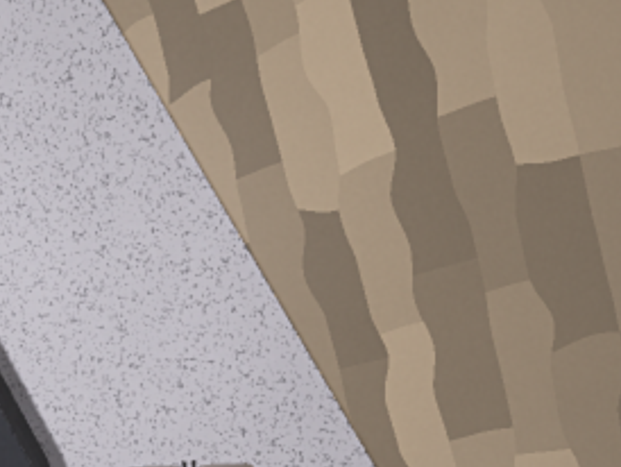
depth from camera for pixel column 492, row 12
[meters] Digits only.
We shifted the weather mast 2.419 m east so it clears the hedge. 0.157
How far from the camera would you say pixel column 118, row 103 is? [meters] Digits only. 0.172
